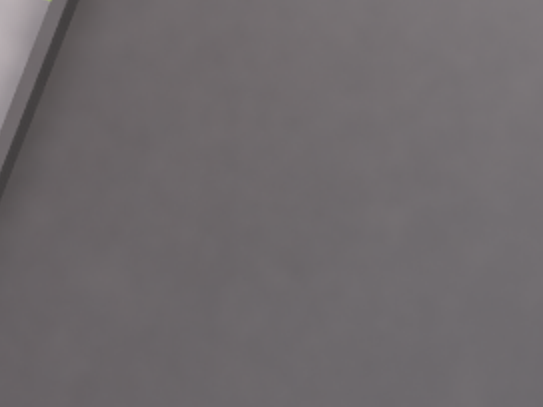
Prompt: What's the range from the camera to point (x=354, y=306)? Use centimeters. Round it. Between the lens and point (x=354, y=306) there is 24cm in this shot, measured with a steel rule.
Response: 24cm

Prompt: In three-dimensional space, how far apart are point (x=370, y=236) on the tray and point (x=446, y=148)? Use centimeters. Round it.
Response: 3cm

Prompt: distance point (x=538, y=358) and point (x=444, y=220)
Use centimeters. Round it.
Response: 5cm

